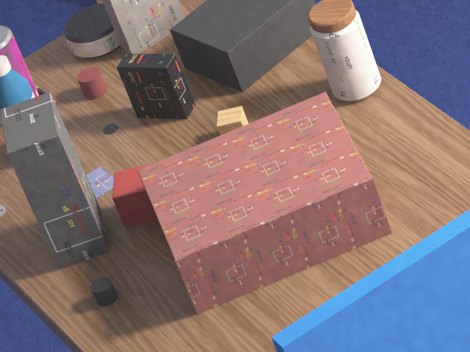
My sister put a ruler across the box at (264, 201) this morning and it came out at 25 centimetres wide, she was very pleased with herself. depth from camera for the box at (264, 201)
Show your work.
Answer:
Physical size ~ 25.0 cm (given)
Opposite edges: (167, 242), (362, 160)
Size in the image = sqrt((362 - 167)**2 + (242 - 160)**2) = 212 px
Focal length ~ 2830 px
Distance from the camera = focal length * physical size / size in the image = 2830 * 25.0 / 212 = 333.7 cm
